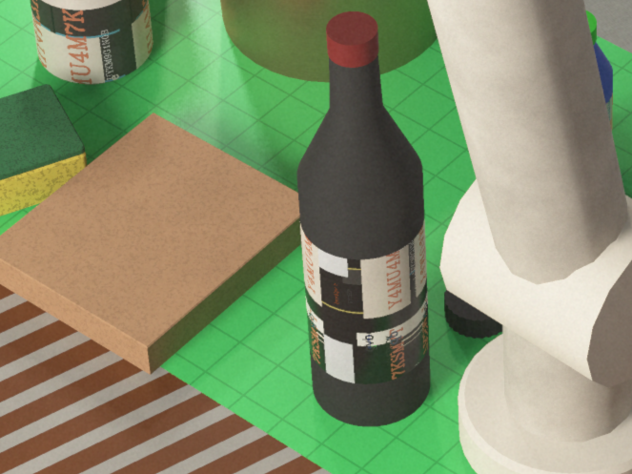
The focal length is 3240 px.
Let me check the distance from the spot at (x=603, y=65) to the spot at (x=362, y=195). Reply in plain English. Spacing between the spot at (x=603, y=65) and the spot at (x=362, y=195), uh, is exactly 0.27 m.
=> Going straight from the spot at (x=603, y=65) to the spot at (x=362, y=195) covers 0.27 m.
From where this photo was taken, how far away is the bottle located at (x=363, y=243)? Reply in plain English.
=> The range from the camera to the bottle located at (x=363, y=243) is 1.92 m.
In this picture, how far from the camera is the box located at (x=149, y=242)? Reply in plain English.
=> The camera is separated from the box located at (x=149, y=242) by 2.13 m.
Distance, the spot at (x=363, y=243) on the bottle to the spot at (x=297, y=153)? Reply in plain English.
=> The distance from the spot at (x=363, y=243) on the bottle to the spot at (x=297, y=153) is 0.3 m.
